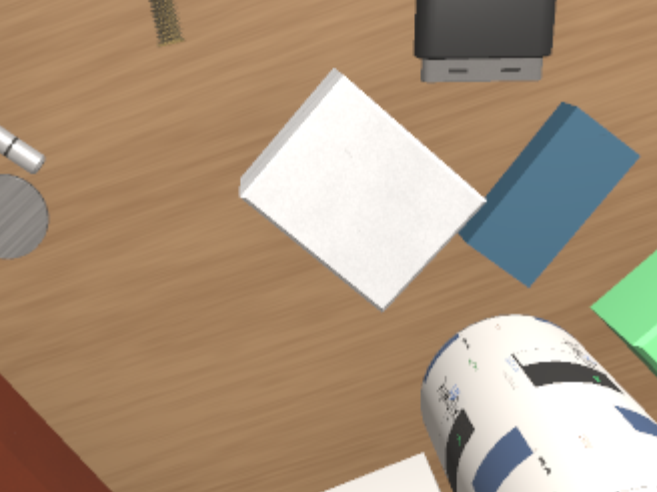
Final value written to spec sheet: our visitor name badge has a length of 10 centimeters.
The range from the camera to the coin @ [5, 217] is 24 centimeters.
